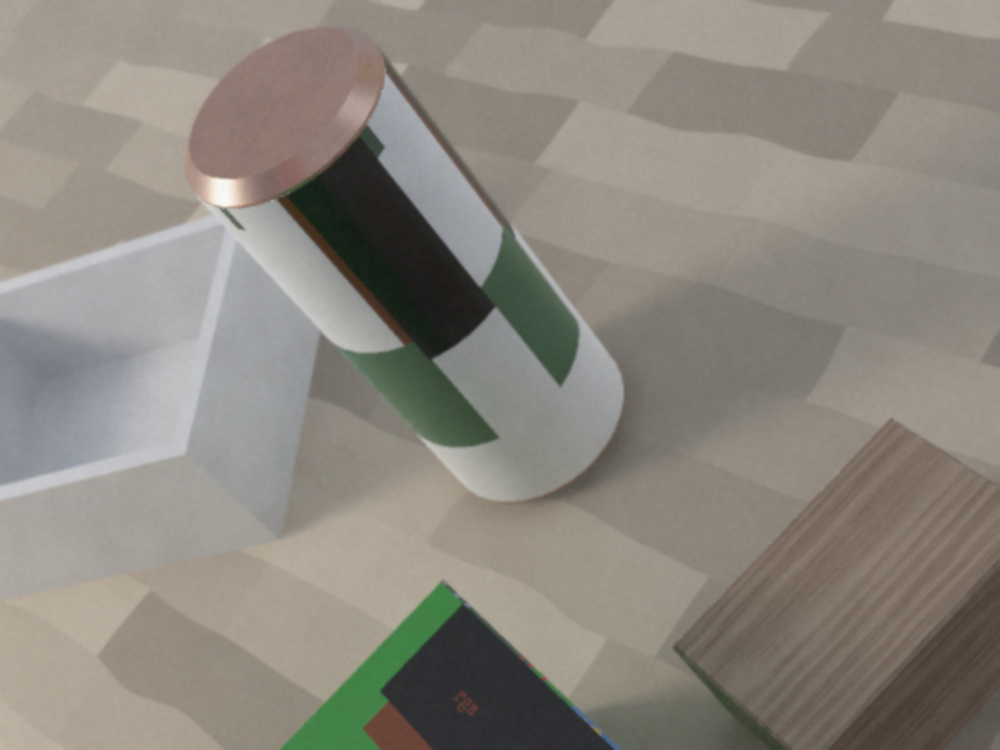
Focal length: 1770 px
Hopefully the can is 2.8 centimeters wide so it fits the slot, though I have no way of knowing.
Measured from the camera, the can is 40.2 centimeters away.
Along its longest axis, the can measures 13.8 centimeters.
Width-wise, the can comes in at 5.2 centimeters.
